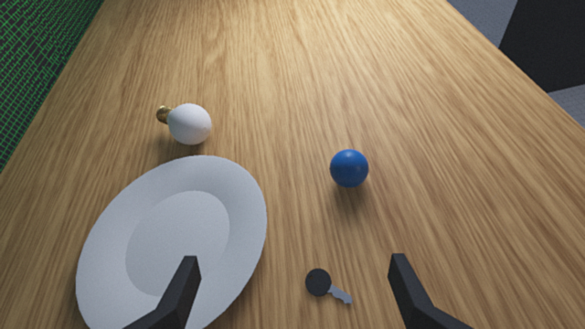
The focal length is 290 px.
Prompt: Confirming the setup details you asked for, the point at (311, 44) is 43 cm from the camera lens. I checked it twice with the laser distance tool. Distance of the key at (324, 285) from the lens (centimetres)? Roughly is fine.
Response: about 22 cm

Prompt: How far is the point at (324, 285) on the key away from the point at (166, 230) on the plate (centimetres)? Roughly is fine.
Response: about 16 cm

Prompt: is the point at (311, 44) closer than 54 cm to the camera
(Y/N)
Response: Y

